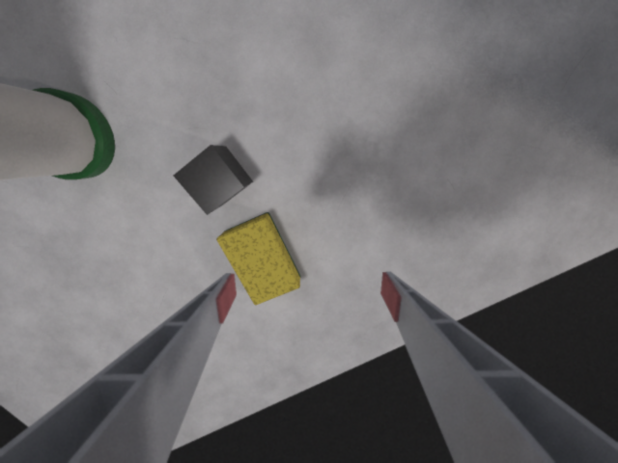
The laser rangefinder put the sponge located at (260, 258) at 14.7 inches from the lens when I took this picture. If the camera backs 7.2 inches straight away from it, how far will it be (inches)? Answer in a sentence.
Going by the figure you gave, it's 21.9 inches.
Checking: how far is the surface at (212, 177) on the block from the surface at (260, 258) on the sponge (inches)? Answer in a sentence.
The surface at (212, 177) on the block and the surface at (260, 258) on the sponge are 5.2 inches apart.
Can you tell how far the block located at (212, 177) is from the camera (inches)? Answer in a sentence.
In camera coordinates, the block located at (212, 177) has a depth of 12.4 inches.
